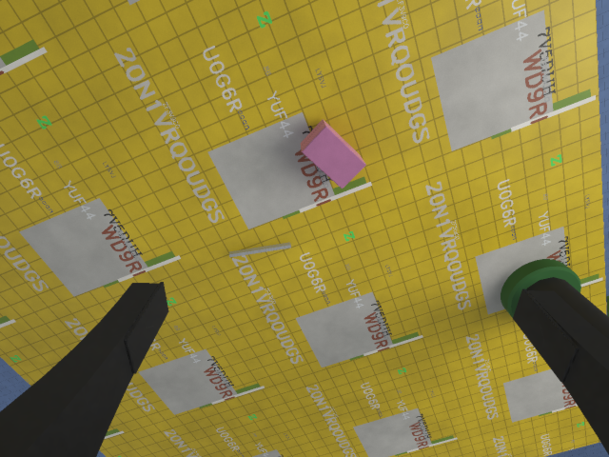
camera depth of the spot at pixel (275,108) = 36.2 cm
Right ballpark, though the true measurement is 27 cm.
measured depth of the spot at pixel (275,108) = 27 cm
